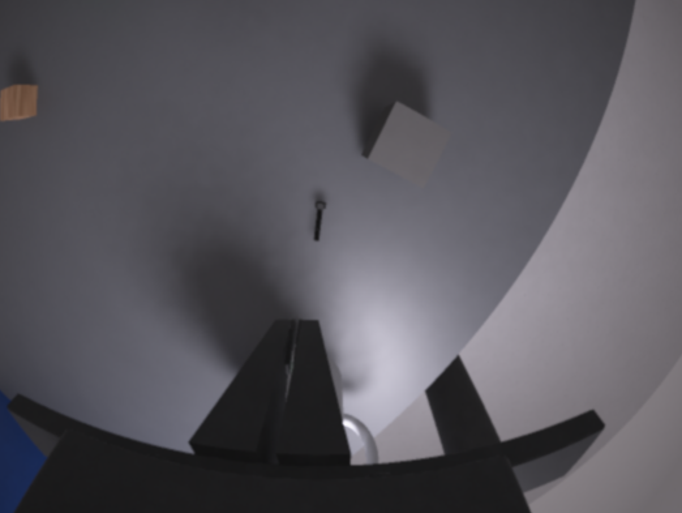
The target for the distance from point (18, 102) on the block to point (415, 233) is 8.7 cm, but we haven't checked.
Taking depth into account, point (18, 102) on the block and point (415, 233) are 33.9 cm apart.
